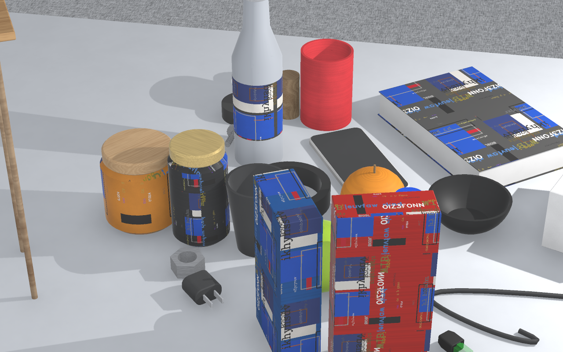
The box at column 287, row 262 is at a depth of 98 cm.
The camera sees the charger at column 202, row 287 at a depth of 113 cm.
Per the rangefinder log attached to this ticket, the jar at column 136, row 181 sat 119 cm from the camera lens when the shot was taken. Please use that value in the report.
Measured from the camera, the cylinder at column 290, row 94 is 143 cm away.
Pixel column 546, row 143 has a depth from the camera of 133 cm.
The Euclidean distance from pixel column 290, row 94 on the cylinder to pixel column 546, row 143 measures 33 cm.
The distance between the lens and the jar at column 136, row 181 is 119 cm.
